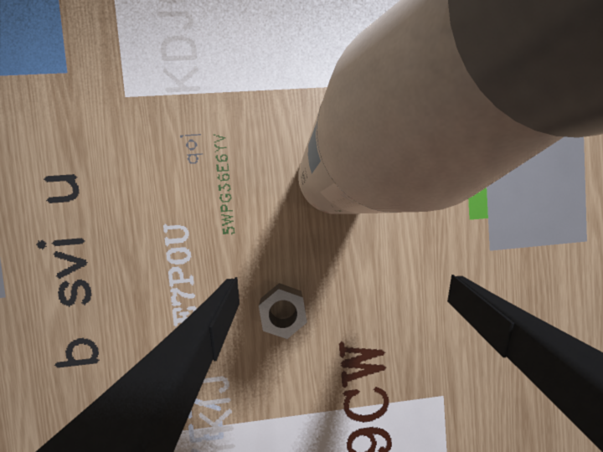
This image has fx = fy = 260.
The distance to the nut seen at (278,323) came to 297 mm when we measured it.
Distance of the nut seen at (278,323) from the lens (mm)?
297 mm
